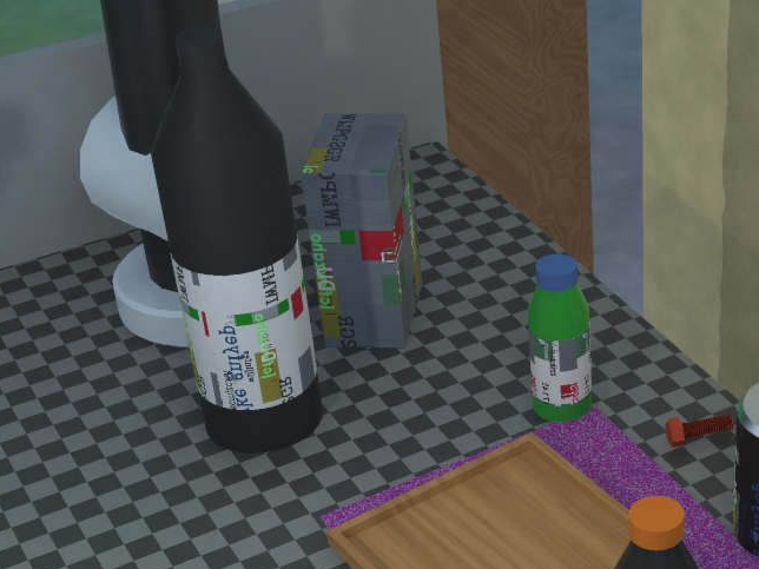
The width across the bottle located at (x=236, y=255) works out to 0.086 meters.
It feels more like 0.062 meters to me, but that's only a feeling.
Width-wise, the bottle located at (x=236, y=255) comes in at 0.086 meters.
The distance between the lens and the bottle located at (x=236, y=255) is 1.141 meters.
